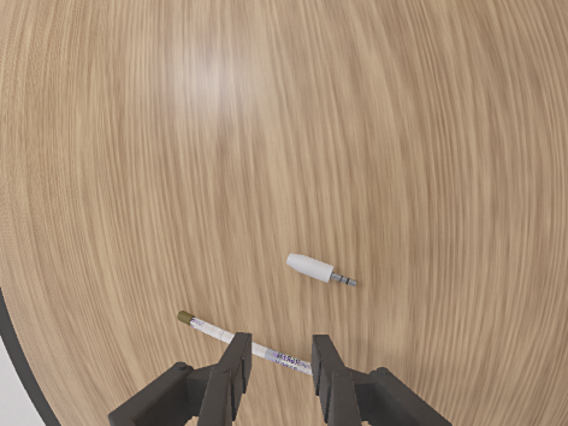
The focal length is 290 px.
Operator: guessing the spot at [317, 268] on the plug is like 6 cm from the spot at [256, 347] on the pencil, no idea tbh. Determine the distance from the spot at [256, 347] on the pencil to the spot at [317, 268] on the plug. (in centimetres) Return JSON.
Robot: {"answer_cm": 6.7}
